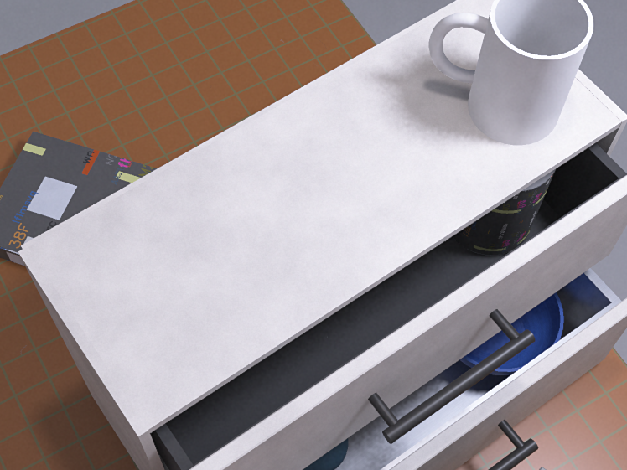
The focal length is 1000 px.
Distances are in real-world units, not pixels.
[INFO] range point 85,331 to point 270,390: 17.9 cm.
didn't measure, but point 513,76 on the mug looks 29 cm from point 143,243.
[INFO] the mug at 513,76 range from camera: 66.8 cm.
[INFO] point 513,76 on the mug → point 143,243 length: 27.4 cm.
